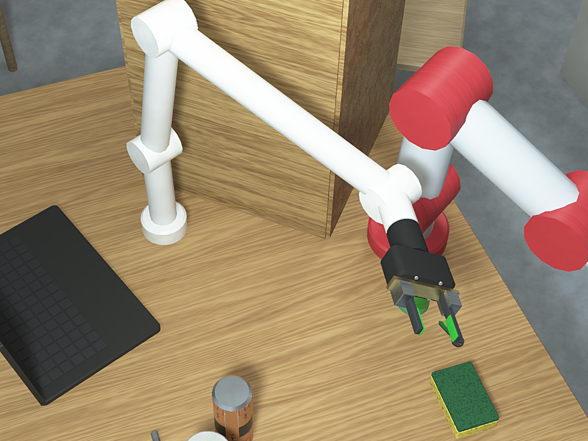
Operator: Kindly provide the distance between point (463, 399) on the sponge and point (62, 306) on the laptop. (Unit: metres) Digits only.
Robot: 0.6
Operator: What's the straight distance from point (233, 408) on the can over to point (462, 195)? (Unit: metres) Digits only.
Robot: 1.5
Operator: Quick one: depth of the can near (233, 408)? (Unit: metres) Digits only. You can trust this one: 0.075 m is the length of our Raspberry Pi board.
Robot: 1.3
